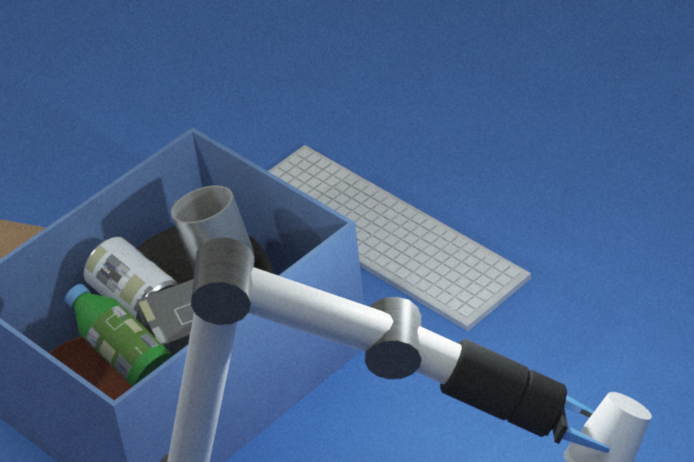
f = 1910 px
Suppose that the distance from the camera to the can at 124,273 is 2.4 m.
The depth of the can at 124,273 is 2.4 m.
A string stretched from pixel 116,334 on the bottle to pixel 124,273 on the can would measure 0.14 m.
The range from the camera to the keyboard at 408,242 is 2.64 m.
